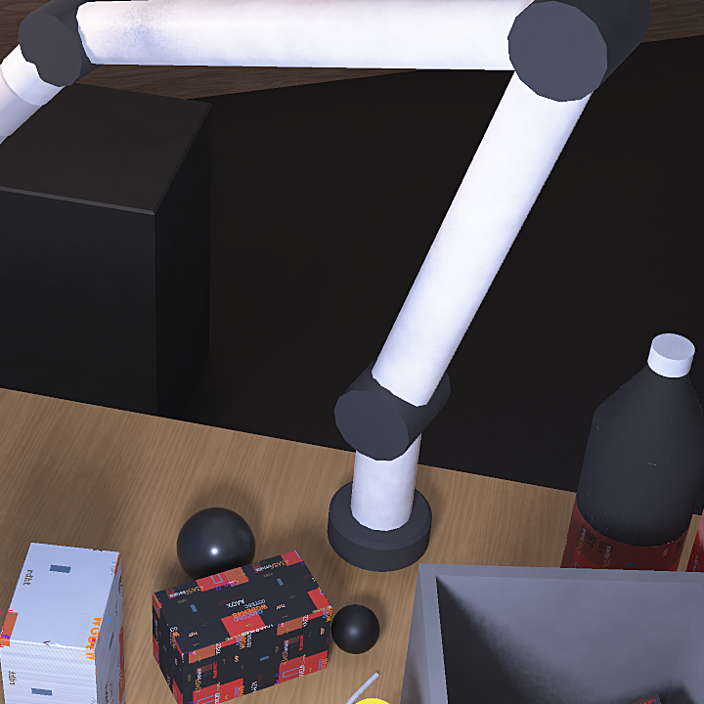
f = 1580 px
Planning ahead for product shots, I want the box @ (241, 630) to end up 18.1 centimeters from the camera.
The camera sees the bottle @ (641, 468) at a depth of 113.6 centimeters.
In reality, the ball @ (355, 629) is 3.8 centimeters wide.
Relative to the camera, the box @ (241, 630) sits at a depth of 120.9 centimeters.
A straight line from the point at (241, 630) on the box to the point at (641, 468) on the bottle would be 32.5 centimeters long.
